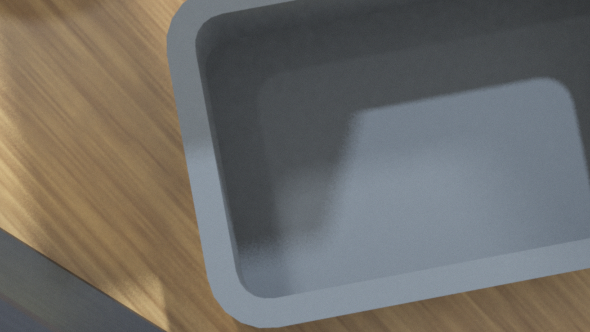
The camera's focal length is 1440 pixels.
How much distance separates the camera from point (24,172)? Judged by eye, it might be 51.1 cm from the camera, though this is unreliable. 38.5 cm
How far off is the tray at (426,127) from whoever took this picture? 38.2 cm
